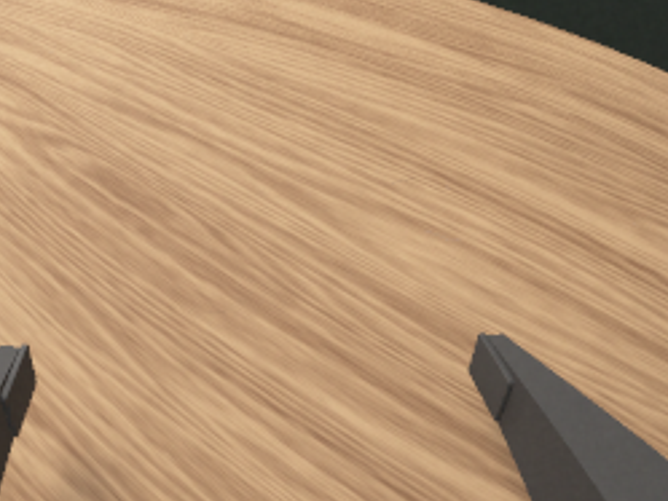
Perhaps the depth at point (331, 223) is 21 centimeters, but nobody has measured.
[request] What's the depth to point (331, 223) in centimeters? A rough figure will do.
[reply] Approximately 16 centimeters.
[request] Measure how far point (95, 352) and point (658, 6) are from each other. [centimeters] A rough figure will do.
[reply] Approximately 43 centimeters.
